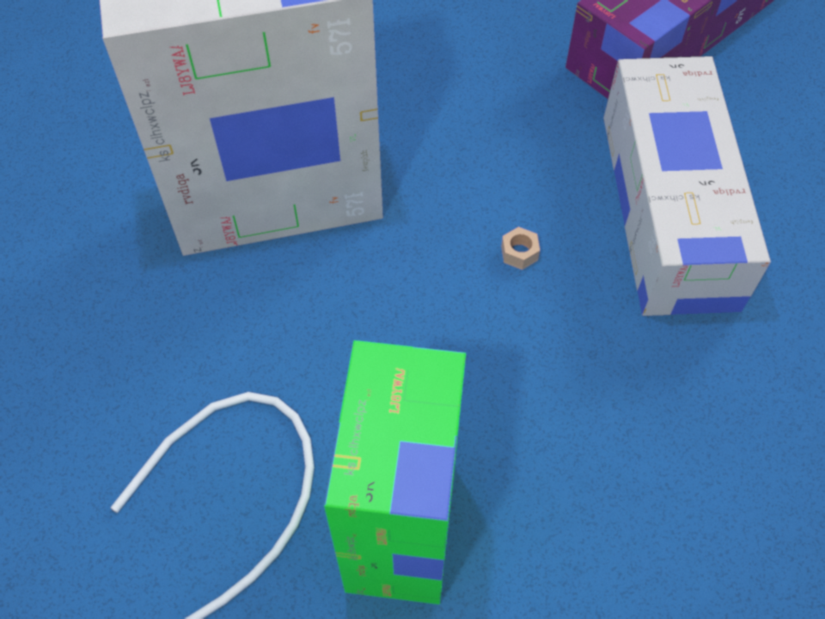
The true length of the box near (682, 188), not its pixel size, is 20 cm.
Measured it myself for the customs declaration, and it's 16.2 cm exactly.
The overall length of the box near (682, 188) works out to 16.2 cm.
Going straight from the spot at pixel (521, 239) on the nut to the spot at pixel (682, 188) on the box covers 10 cm.
